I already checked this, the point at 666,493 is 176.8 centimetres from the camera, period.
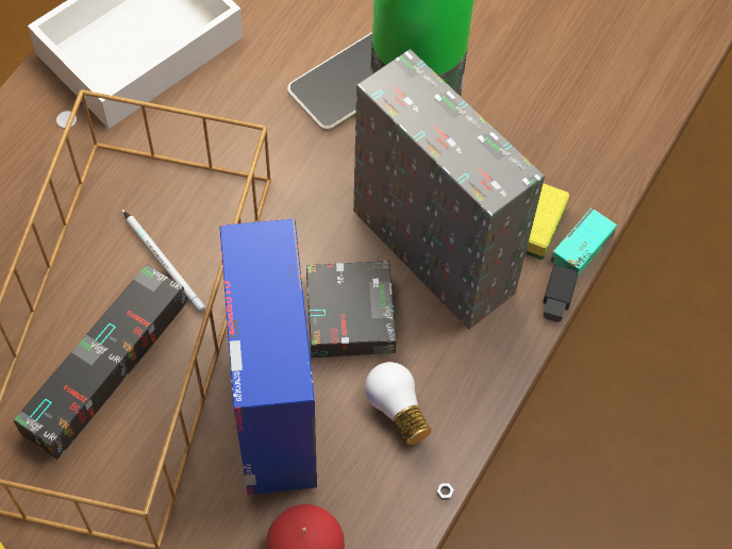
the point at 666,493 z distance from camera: 176.8 centimetres
